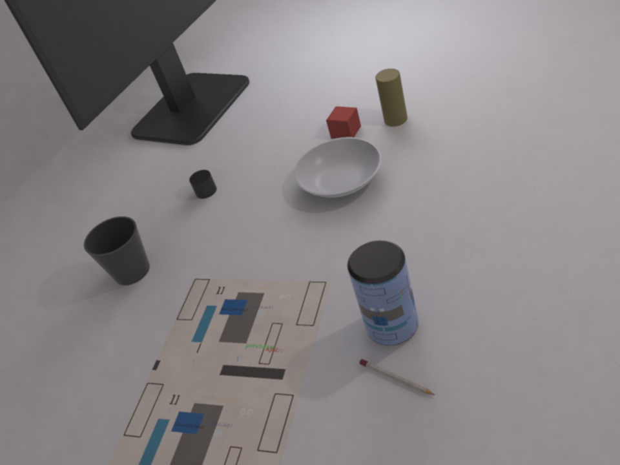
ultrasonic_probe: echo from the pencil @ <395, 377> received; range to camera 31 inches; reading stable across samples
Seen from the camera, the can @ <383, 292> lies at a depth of 30 inches.
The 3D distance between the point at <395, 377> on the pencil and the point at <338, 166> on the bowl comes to 16 inches.
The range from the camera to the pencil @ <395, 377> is 31 inches.
